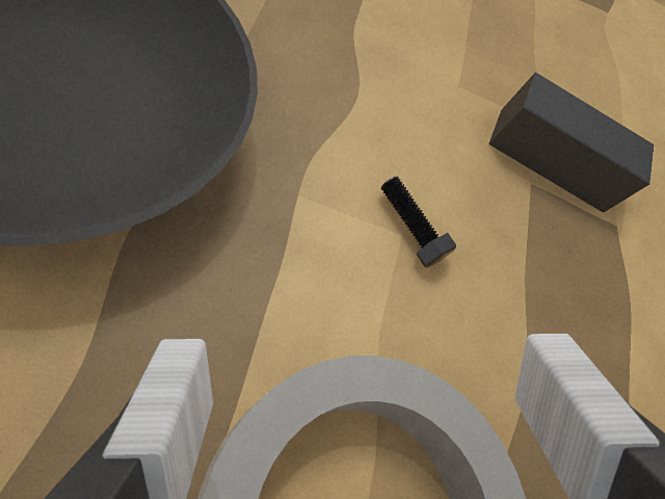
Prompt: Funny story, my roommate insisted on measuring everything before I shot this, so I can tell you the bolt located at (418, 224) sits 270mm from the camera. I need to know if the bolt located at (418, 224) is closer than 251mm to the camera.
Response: No

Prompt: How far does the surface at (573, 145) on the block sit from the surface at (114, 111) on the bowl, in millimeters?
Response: About 276mm

